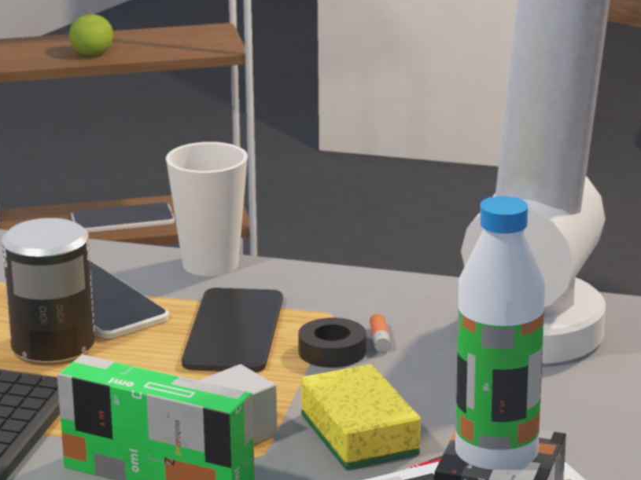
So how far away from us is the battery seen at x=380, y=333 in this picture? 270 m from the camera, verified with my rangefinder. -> About 1.77 m, going by the photo. Is 270 m a typo?
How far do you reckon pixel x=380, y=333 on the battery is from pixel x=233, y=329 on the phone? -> Just about 0.13 m.
